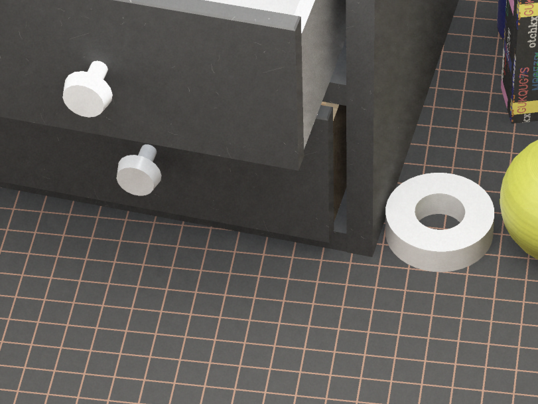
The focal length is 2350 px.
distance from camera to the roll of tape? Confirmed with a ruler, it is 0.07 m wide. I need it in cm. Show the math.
Actual span ≈ 7.0 cm (as stated)
Edges: (385, 222), (493, 222)
Span in the image = 493 - 385 = 108 px
Depth = focal length × actual span / span in the image = 2350 × 7.0 / 108 = 152.3 cm
